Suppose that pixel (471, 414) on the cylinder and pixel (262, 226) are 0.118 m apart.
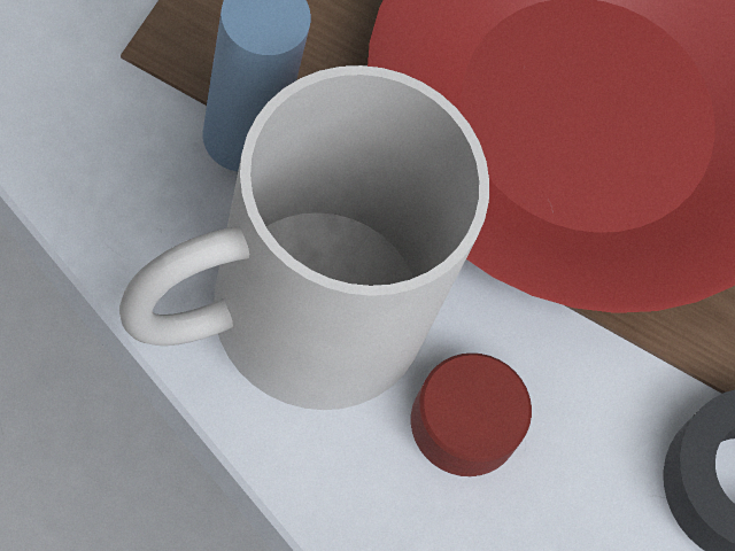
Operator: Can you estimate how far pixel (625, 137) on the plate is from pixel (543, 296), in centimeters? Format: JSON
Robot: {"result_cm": 7.9}
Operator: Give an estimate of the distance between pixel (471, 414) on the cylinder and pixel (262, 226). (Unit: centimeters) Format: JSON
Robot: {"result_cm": 11.8}
